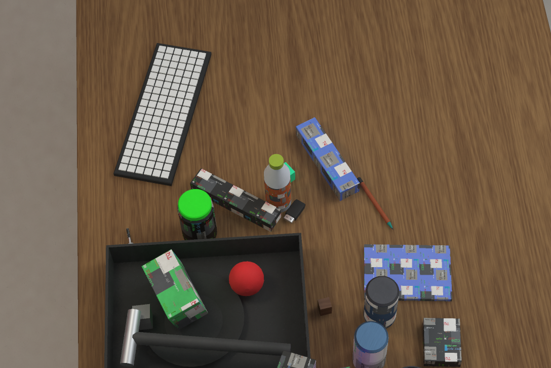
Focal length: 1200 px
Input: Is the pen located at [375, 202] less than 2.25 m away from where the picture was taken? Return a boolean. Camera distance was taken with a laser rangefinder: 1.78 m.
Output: true
